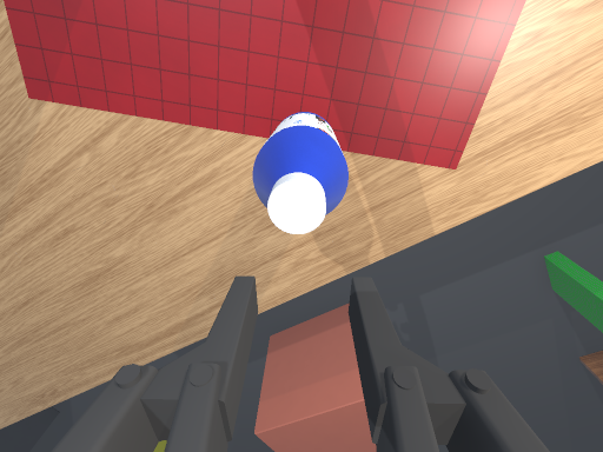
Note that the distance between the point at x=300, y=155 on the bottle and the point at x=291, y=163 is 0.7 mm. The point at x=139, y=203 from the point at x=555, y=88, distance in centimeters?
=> 43.3 cm
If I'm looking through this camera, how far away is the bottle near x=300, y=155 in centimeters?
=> 16.1 cm
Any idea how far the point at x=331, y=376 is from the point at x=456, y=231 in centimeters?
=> 87.4 cm
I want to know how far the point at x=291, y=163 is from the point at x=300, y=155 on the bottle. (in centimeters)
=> It looks closer to 0.7 cm, so I'd double-check that 0.7 mm.
